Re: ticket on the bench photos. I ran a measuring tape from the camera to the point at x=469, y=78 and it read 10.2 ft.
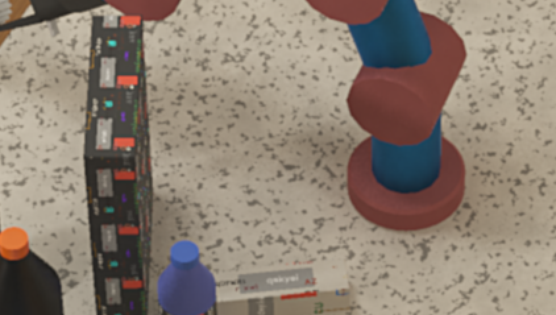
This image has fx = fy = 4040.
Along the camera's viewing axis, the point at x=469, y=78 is 10.2 ft out.
